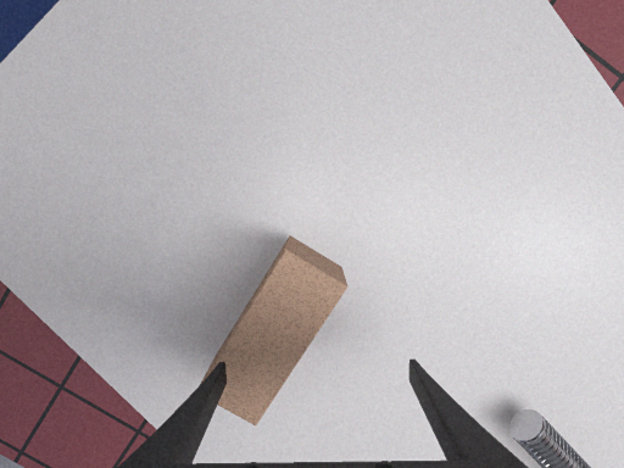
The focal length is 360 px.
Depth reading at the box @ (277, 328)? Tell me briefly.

Around 16.4 centimeters.

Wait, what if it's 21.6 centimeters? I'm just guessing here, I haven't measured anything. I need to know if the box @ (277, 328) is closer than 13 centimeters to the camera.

no

